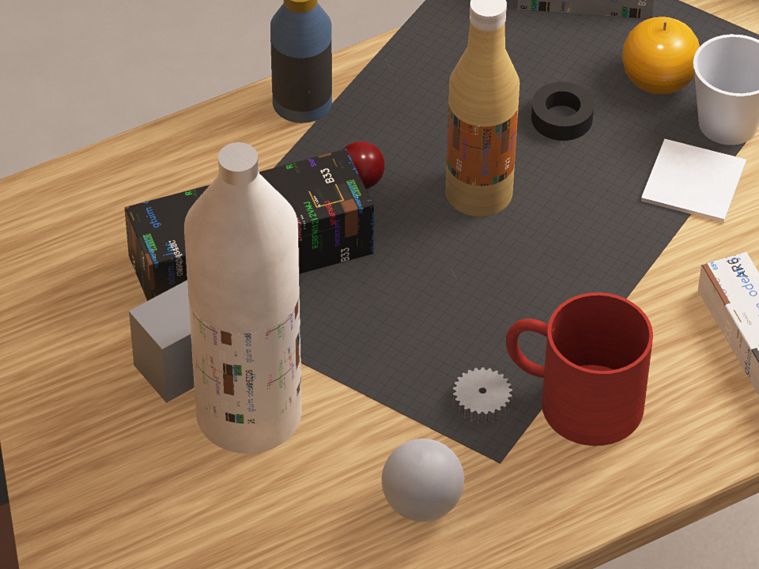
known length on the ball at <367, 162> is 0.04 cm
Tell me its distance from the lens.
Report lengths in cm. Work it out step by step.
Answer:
0.04 cm can't be right, so I'll go by the picture.
Real size ≈ 4.0 cm
Endpoints: (357, 141), (379, 180)
Size in the image = √((379 − 357)² + (180 − 141)²) = 45 px
Focal length ≈ 2920 px
Distance = focal length × real size ÷ size in the image = 2920 × 4.0 ÷ 45 = 259.6 cm
